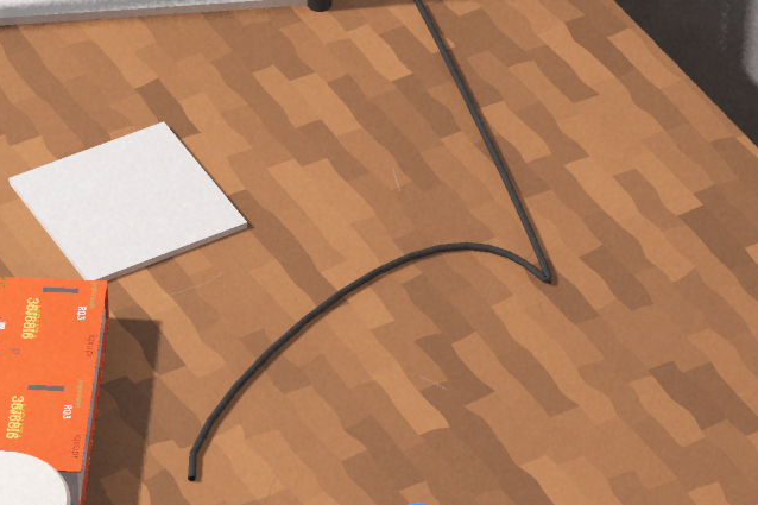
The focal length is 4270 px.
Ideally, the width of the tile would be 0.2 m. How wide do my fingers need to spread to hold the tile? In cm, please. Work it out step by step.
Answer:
Distance from the camera ≈ 251.5 cm
Edges: (49, 232), (205, 173)
Size in pixels = √((205 − 49)² + (232 − 173)²) = 167 px
Physical size = distance from the camera × size in pixels / focal length = 251.5 × 167 / 4270 = 9.8 cm
